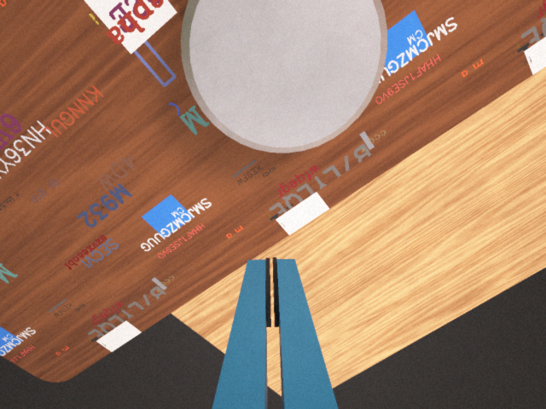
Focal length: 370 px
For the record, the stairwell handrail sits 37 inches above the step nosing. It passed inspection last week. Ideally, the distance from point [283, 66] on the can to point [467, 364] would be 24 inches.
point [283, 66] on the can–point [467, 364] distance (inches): 75
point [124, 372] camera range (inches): 61
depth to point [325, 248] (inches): 9
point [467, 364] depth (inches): 65
